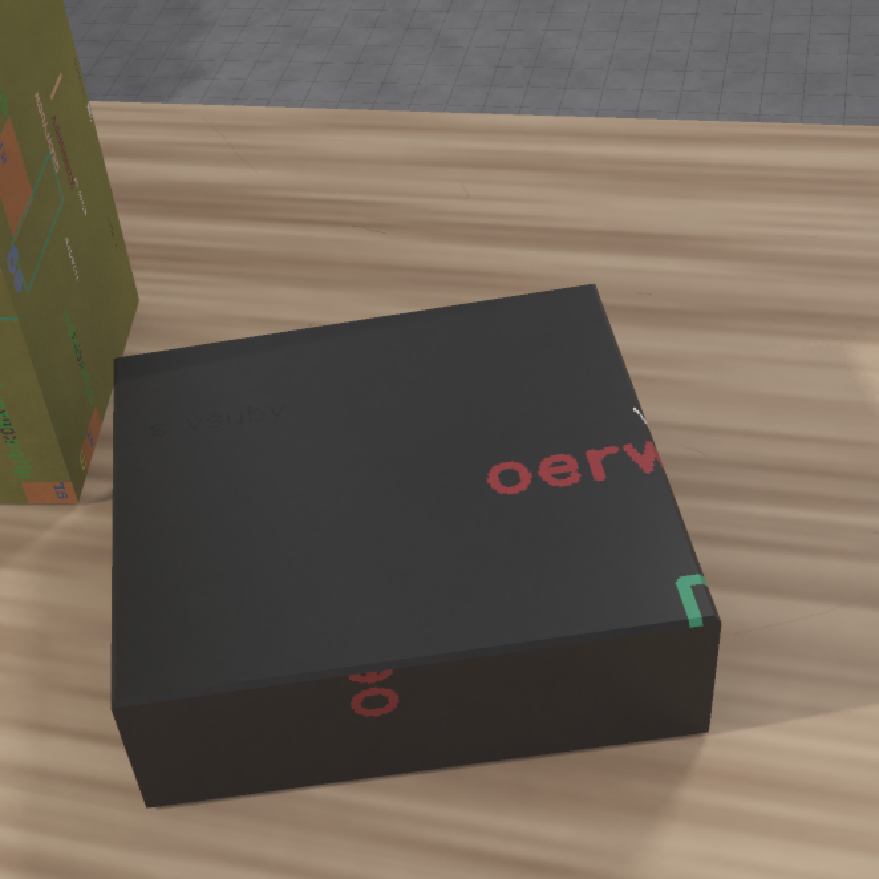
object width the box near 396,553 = 8 centimetres
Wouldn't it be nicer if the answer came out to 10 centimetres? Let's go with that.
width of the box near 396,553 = 8 centimetres
